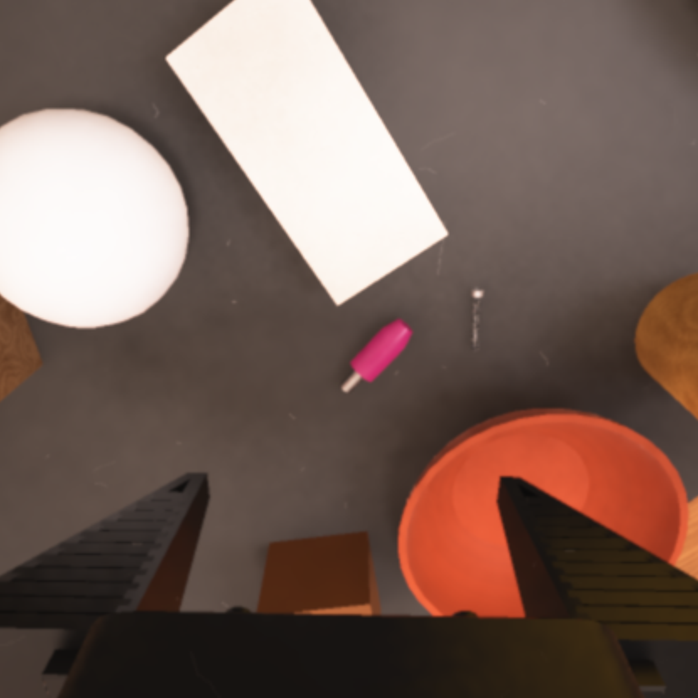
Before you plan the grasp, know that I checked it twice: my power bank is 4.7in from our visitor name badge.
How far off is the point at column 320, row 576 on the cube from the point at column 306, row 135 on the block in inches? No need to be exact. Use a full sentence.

As the crow flies, the point at column 306, row 135 on the block to the point at column 320, row 576 on the cube is 7in.

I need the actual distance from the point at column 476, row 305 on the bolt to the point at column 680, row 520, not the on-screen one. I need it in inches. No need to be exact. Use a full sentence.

In the real scene, the point at column 476, row 305 on the bolt and the point at column 680, row 520 are separated by 5in, point to point.

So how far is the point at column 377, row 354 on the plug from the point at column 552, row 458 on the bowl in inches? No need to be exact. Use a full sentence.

Measured in 3D, the distance from the point at column 377, row 354 on the plug to the point at column 552, row 458 on the bowl is 4in.

